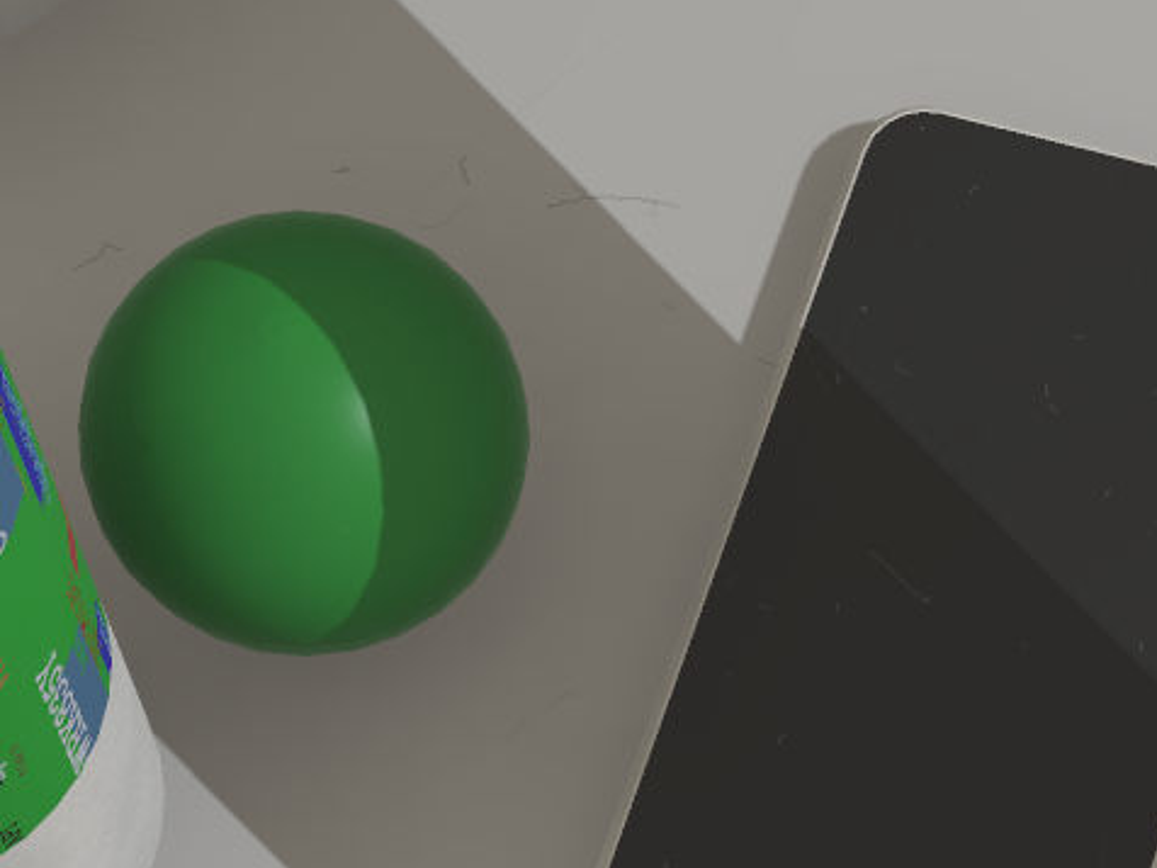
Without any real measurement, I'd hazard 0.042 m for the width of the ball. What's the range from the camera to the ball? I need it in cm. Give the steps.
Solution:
Actual size ≈ 5.6 cm
Opposite edges: (145, 274), (463, 592)
Apparent size = √((463 - 145)² + (592 - 274)²) = 450 px
Focal length ≈ 6840 px
Distance = focal length · actual size / apparent size = 6840 · 5.6 / 450 = 85.1 cm
